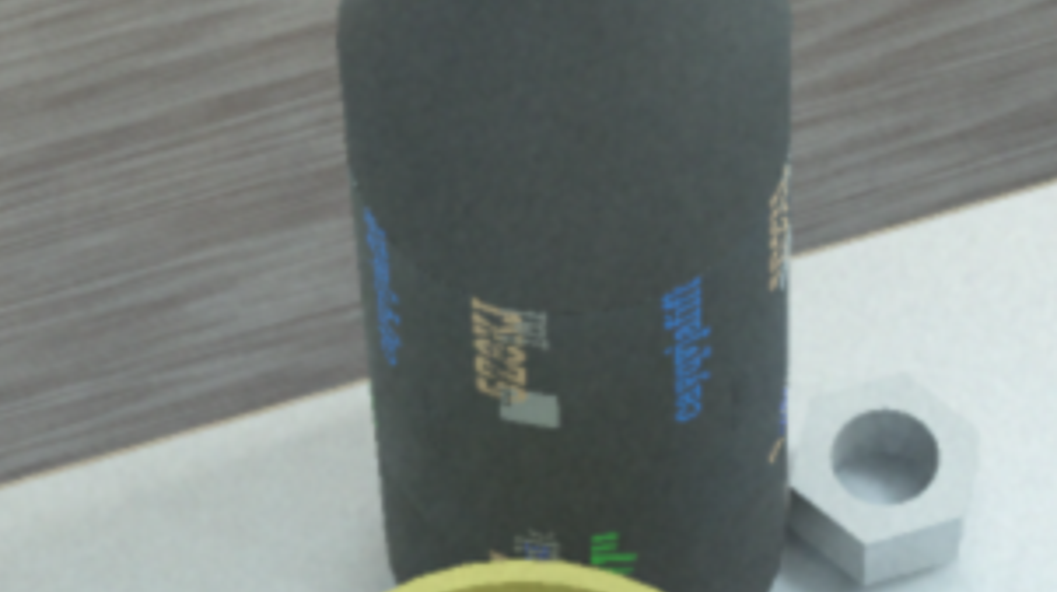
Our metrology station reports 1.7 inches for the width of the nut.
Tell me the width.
1.7 inches
